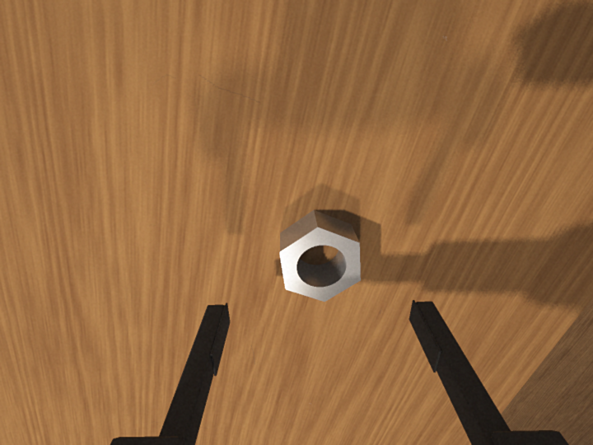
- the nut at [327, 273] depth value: 168 mm.
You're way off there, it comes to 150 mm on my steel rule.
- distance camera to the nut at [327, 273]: 150 mm.
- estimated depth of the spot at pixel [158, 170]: 134 mm.
